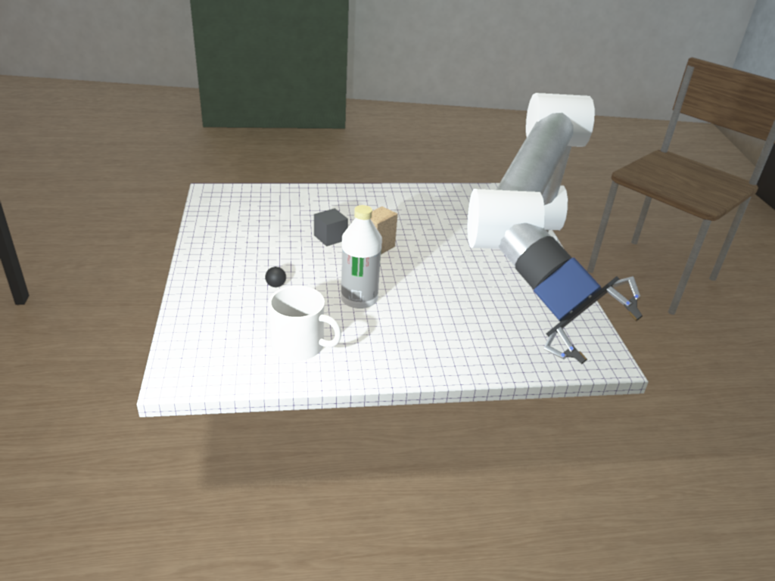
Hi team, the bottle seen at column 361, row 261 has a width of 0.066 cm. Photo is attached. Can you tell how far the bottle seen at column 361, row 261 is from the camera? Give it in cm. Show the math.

0.066 cm can't be right, so I'll go by the picture.
True size ~ 6.6 cm
Endpoints: (342, 256), (380, 257)
Size in the image = sqrt((380 - 342)**2 + (257 - 256)**2) = 38 px
Focal length ~ 670 px
Depth = focal length * true size / size in the image = 670 * 6.6 / 38 = 116.4 cm
